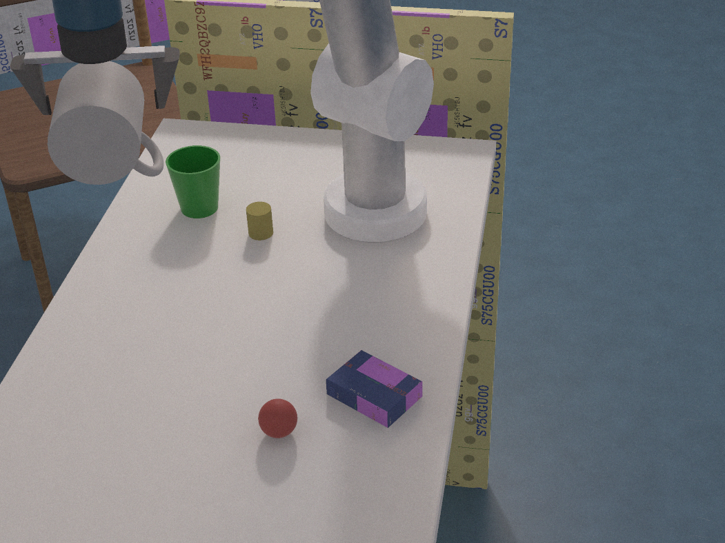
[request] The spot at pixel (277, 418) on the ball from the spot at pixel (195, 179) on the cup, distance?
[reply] 42.9 cm.
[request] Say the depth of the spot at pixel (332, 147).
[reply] 168.6 cm.
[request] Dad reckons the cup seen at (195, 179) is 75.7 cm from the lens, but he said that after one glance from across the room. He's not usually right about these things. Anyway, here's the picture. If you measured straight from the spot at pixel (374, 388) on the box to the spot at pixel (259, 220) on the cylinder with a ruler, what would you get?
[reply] 34.2 cm.
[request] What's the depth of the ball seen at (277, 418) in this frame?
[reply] 119.6 cm.
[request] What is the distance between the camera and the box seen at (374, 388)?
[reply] 124.4 cm.
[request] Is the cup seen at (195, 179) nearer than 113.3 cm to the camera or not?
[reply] No.
